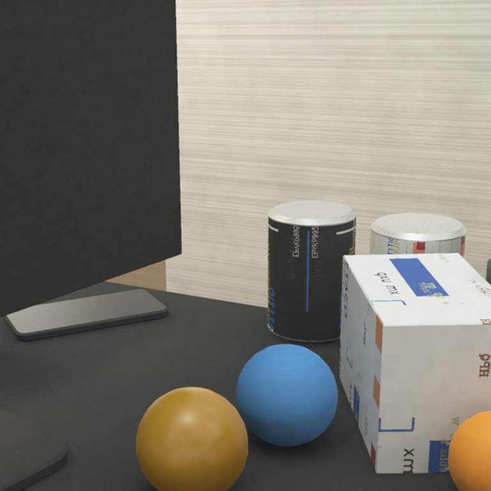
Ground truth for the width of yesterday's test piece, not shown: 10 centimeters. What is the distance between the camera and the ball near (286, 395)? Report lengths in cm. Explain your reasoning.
Real span: about 6.4 cm
Edges: (236, 395), (337, 395)
Span in pixels = 337 - 236 = 101 px
Focal length: about 890 px
Distance = focal length * real span / span in pixels = 890 * 6.4 / 101 = 56.4 cm
